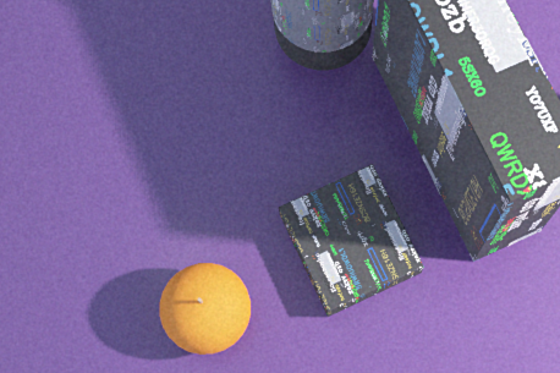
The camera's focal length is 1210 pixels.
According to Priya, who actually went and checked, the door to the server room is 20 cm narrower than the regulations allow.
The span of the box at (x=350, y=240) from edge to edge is 8 cm.
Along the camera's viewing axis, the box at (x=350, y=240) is 87 cm out.
